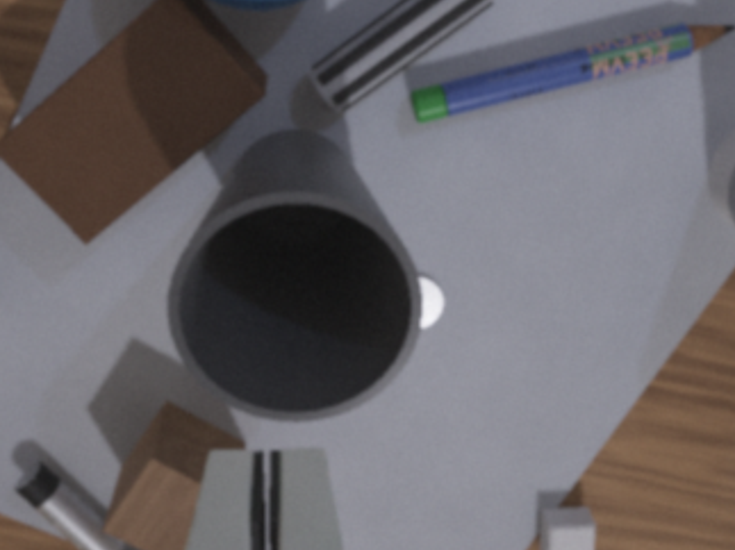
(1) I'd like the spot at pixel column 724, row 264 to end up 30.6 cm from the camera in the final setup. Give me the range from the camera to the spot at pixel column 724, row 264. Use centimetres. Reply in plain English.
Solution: The scene depth at the spot at pixel column 724, row 264 is 33.5 cm.
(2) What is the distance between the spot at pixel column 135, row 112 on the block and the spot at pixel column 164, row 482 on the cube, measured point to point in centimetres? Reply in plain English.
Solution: In the real scene, the spot at pixel column 135, row 112 on the block and the spot at pixel column 164, row 482 on the cube are separated by 13.7 cm, point to point.
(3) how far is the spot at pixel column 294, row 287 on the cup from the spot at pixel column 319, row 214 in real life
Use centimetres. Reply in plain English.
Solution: From the spot at pixel column 294, row 287 on the cup to the spot at pixel column 319, row 214 it is 3.4 cm.
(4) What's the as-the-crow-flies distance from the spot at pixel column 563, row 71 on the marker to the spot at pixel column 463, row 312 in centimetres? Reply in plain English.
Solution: Measured point to point, the spot at pixel column 563, row 71 on the marker and the spot at pixel column 463, row 312 are 10 cm apart.
